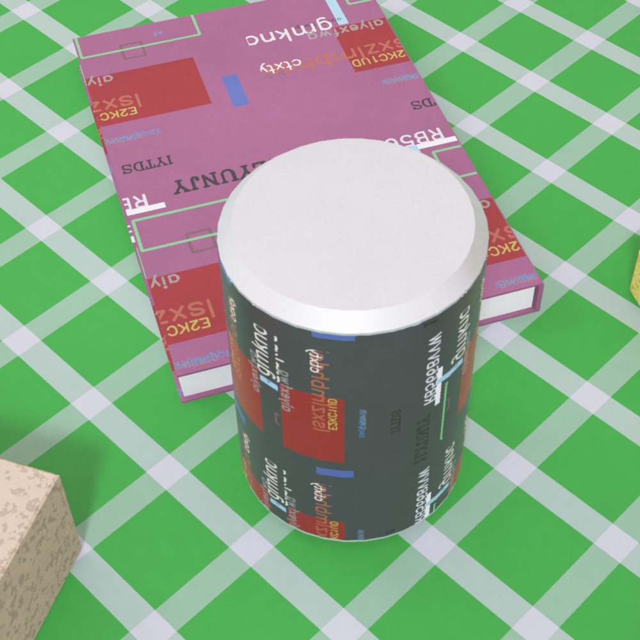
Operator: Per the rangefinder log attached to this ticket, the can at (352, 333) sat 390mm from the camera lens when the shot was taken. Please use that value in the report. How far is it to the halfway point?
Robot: 195mm
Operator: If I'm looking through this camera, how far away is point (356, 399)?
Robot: 416mm
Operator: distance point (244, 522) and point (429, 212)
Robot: 157mm
